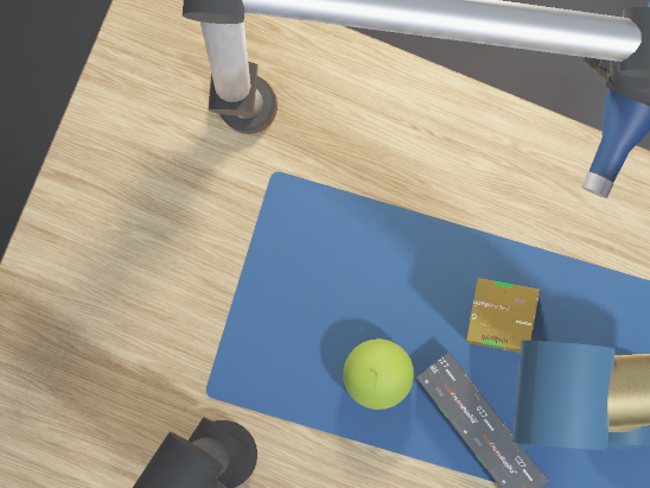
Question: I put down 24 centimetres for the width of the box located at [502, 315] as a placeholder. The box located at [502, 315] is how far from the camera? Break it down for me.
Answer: True size ≈ 7.0 cm
Endpoints: (473, 310), (533, 321)
Size in pixels = √((533 - 473)² + (321 - 310)²) = 61 px
Focal length ≈ 2240 px
Depth = focal length · true size / size in pixels = 2240 · 7.0 / 61 = 257.0 cm
